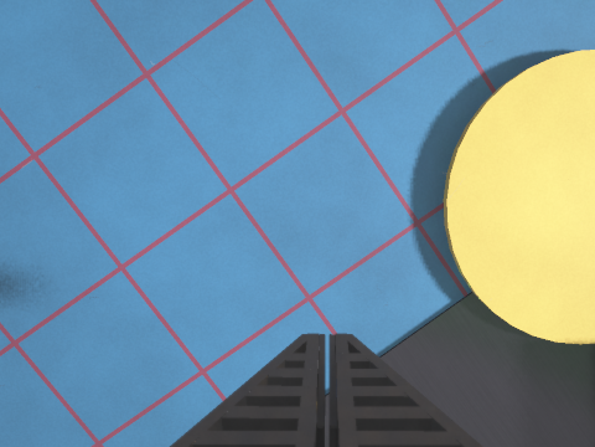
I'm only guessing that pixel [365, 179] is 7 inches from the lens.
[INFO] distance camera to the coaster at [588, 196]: 6 inches.
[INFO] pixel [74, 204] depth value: 6 inches.
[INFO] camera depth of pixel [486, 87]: 6 inches.
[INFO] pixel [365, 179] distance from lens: 6 inches.
